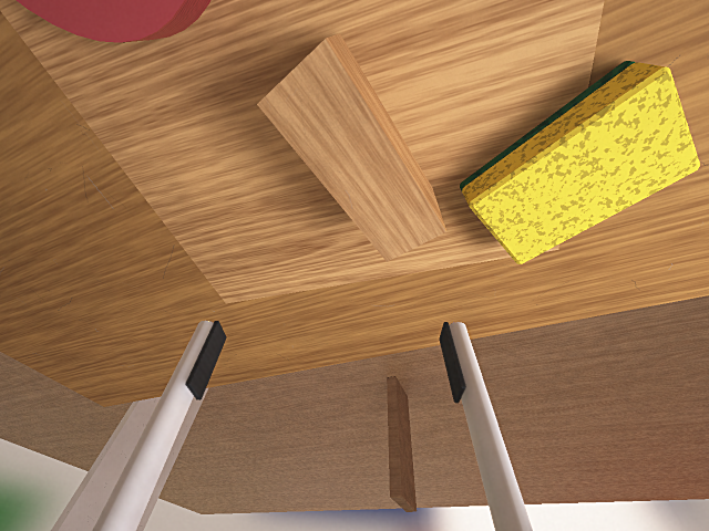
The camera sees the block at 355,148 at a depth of 12.7 cm.
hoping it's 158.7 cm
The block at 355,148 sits 12.7 cm from the camera.
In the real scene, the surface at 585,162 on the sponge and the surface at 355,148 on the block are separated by 11.5 cm, point to point.
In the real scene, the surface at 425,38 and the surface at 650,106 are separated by 10.4 cm, point to point.
